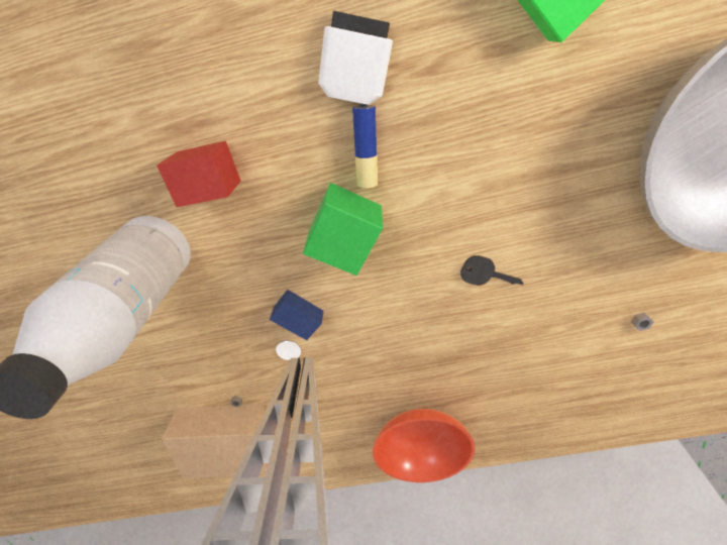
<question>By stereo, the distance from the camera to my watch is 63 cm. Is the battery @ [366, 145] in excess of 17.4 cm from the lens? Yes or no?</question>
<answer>yes</answer>
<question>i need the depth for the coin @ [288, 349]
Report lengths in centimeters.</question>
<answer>36.7</answer>
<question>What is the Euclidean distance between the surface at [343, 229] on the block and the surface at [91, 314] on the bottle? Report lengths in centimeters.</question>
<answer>14.6</answer>
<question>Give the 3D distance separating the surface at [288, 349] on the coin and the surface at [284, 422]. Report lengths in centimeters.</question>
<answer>23.1</answer>
